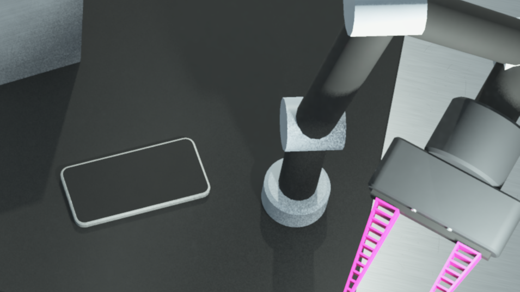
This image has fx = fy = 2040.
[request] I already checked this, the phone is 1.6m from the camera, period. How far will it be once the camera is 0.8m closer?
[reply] It works out to 0.8m.
